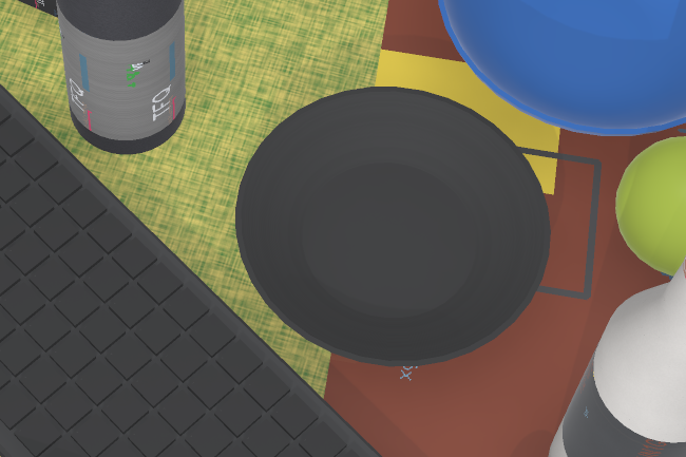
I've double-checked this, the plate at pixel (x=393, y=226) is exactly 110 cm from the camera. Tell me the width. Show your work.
Depth ≈ 110.0 cm, as given
Opposite edges: (235, 226), (549, 226)
Size in pixels = 549 - 235 = 314 px
Focal length ≈ 1780 px
Physical size = depth * size in pixels / focal length = 110.0 * 314 / 1780 = 19.4 cm
